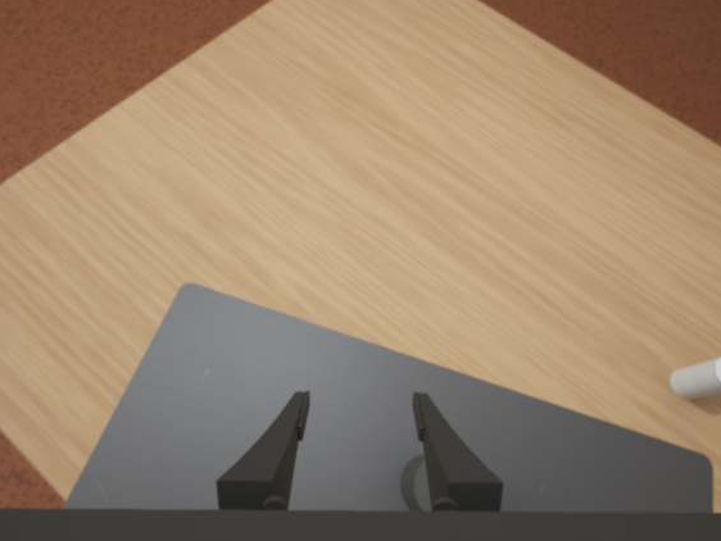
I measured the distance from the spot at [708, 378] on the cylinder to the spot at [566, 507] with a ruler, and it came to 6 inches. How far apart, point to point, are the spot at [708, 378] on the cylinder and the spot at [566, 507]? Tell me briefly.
I get 6 inches.
